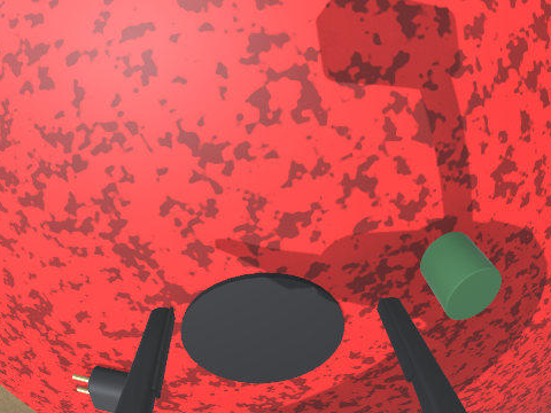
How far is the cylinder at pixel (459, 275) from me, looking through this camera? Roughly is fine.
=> 15 cm.
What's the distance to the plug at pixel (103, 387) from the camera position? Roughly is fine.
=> 20 cm.
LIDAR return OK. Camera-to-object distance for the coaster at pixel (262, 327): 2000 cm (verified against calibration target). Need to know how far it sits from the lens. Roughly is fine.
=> That 2000 cm doesn't fit this picture. I'd estimate 20 cm.
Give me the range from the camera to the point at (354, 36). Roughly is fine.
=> 13 cm.
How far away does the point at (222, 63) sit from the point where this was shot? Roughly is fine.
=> 13 cm.
